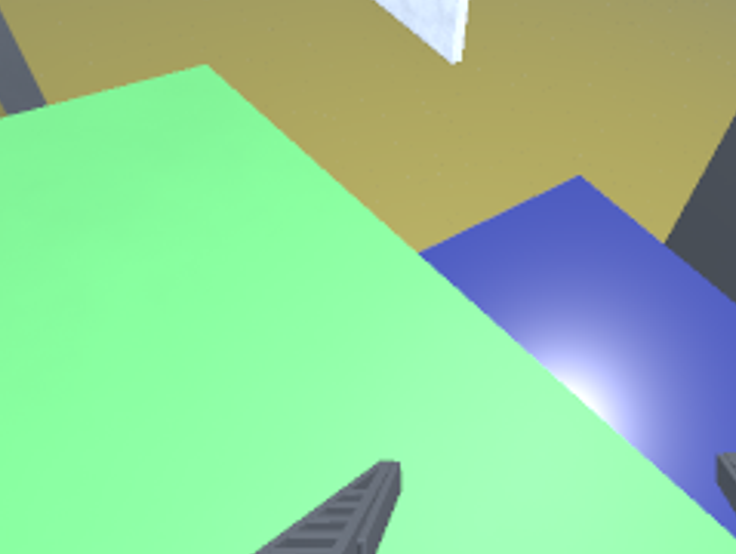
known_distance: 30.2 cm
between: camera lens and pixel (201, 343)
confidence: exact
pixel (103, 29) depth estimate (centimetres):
204.1
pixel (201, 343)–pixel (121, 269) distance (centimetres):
6.4
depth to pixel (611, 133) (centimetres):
175.4
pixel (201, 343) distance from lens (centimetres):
30.2
